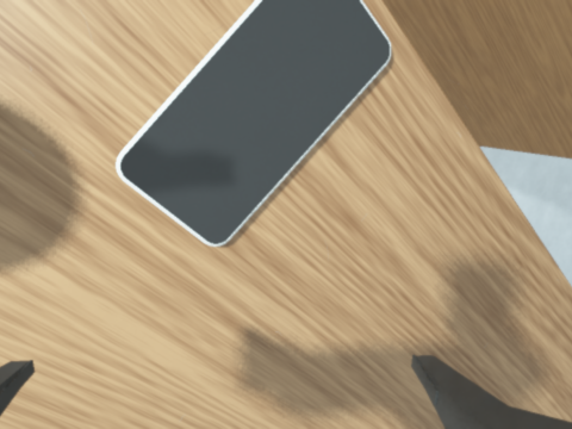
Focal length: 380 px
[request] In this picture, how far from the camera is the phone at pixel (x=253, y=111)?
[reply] 20.2 centimetres
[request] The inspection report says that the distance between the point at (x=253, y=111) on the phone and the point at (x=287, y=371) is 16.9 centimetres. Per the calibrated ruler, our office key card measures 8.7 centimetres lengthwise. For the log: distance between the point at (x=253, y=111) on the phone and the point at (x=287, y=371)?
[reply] 16.9 centimetres
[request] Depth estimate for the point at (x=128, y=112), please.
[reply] 17.4 centimetres
